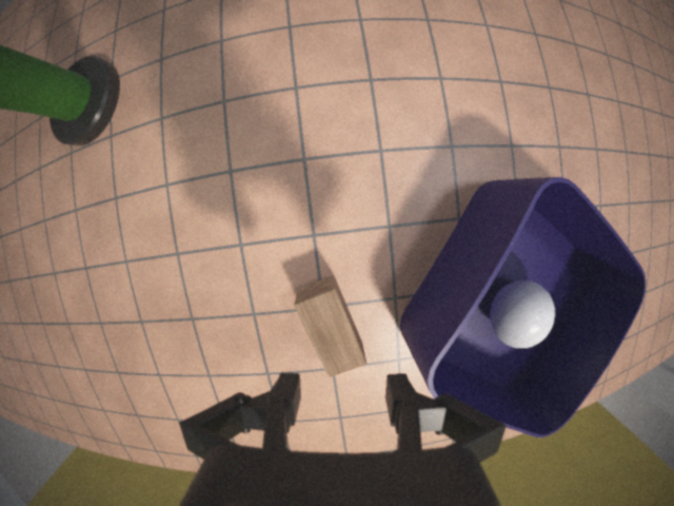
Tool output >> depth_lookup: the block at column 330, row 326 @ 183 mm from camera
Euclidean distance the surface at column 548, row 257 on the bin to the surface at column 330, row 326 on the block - 182 mm
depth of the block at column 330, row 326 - 183 mm
